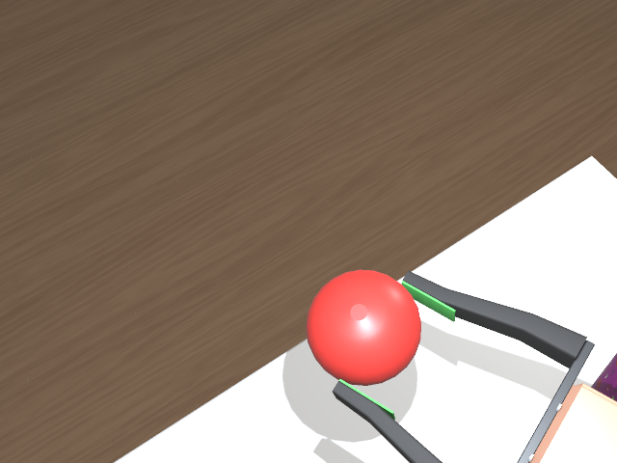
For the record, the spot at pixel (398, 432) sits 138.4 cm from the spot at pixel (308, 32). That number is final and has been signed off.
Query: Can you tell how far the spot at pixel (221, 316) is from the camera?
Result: The depth is 139 cm.
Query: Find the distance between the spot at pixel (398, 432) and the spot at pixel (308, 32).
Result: That's given as 138.4 cm.
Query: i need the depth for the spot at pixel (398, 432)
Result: Depth: 41.8 cm.
